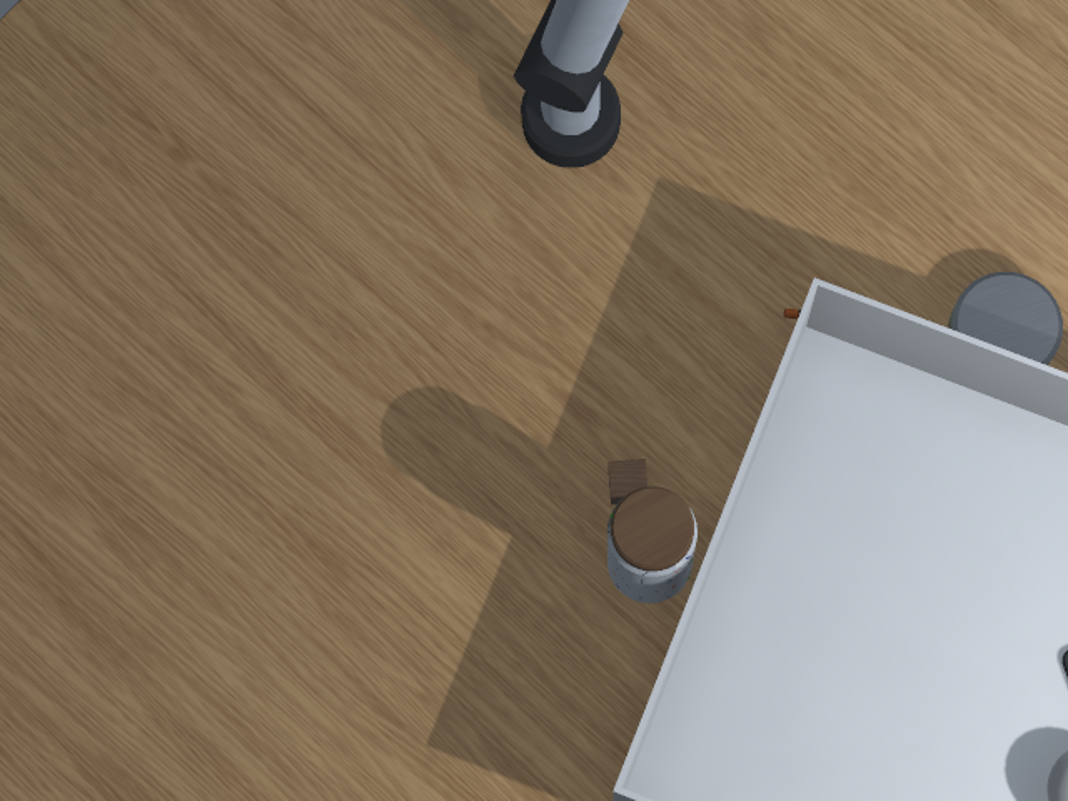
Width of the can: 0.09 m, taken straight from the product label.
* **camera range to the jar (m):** 2.07
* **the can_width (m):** 0.09
